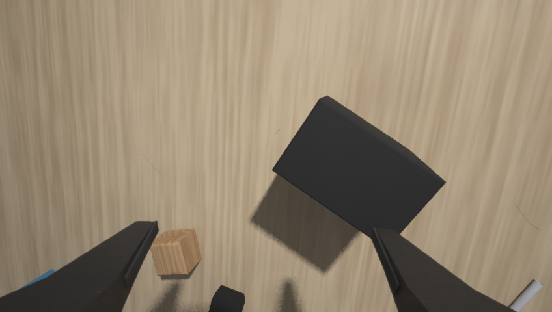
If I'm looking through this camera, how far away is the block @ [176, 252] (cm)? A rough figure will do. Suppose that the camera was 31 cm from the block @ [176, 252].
31

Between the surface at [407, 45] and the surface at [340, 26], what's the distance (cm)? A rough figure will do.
6

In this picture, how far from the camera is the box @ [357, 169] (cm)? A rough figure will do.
18

